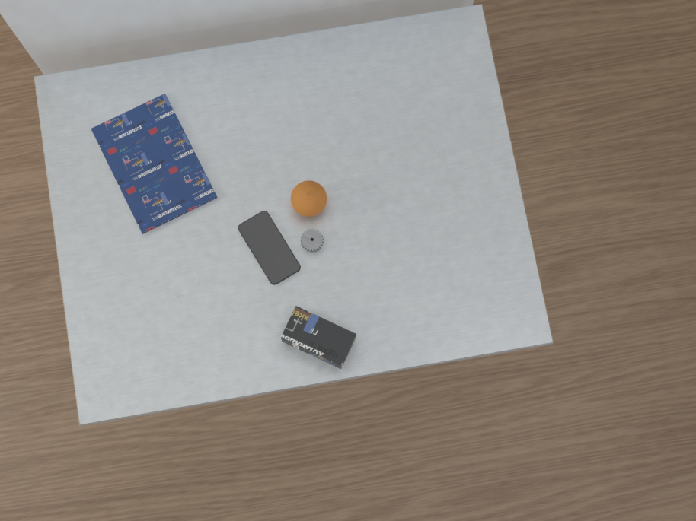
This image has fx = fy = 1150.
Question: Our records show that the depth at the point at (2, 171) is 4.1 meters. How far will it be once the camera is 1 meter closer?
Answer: 3.1 meters

